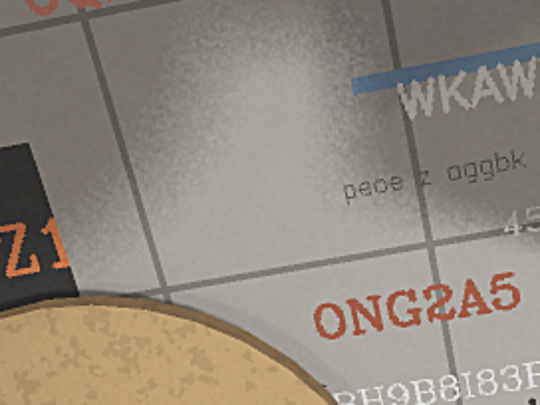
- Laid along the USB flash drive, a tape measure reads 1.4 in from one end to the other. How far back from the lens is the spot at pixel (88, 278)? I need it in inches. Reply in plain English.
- The range from the camera to the spot at pixel (88, 278) is 6 in.
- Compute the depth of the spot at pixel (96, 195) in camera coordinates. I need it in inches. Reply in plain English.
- The distance between the lens and the spot at pixel (96, 195) is 5.8 in.
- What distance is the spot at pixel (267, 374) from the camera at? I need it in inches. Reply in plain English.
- The depth of the spot at pixel (267, 374) is 5.8 in.
